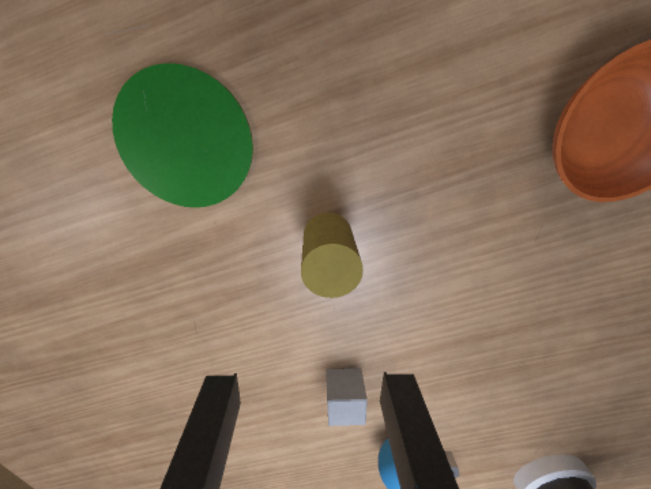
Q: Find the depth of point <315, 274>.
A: 17.8 cm.
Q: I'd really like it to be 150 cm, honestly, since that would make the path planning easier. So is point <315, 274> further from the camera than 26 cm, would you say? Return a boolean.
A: False
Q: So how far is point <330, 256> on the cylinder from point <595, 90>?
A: 20.2 cm.
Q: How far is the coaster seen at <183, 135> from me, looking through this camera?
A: 18.8 cm.
